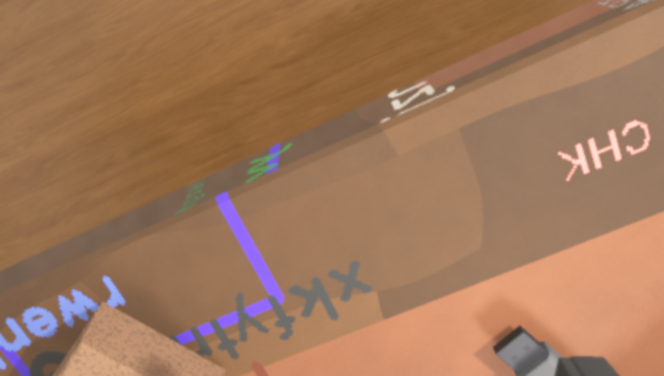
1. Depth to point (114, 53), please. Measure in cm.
approximately 101.6cm
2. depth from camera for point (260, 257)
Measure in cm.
approximately 21cm
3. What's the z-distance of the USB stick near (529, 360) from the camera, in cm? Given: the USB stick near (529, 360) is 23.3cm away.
23.3cm
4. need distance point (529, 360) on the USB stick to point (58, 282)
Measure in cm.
approximately 16.7cm
